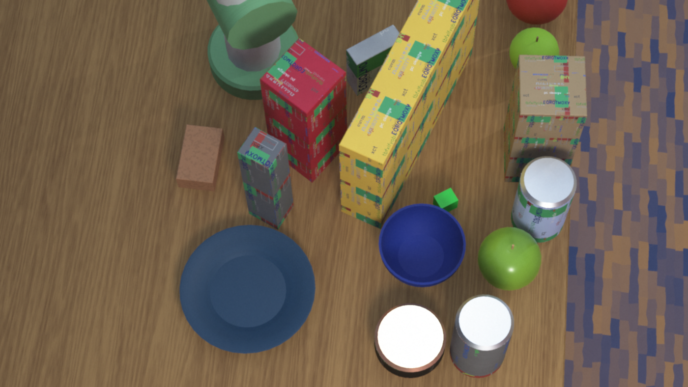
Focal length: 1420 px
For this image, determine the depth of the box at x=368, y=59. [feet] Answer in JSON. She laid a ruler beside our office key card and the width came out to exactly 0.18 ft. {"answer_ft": 5.8}
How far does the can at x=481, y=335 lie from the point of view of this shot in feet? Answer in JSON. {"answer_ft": 5.2}
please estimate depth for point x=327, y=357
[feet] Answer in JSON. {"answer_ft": 5.6}
